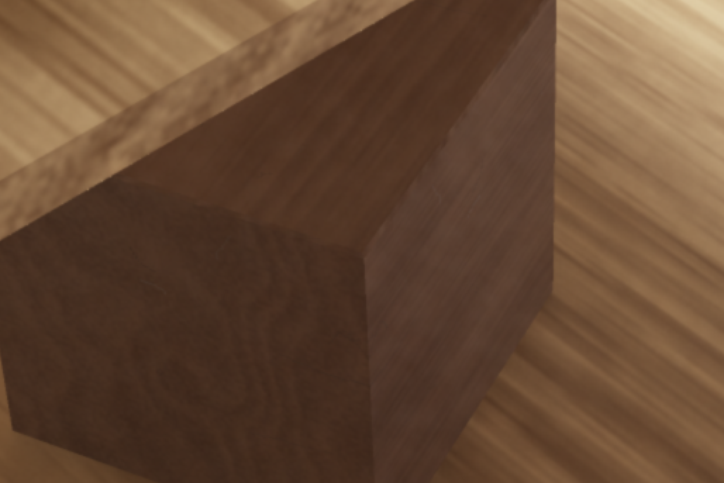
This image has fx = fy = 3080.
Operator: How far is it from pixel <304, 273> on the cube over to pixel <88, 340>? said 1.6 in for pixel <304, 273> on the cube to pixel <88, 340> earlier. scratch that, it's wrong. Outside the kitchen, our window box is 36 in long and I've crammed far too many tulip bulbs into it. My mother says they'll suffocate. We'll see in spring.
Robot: 1.8 in
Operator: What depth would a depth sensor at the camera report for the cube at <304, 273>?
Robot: 15.9 in
